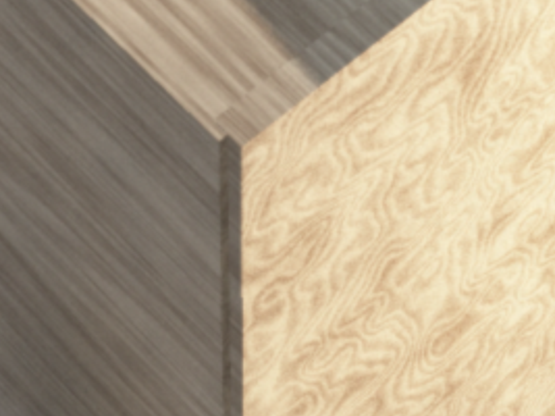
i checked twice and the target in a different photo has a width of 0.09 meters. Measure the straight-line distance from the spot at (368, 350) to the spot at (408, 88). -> 0.17 meters.
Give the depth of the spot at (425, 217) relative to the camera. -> 1.36 meters.
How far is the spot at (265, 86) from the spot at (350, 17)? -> 0.04 meters.
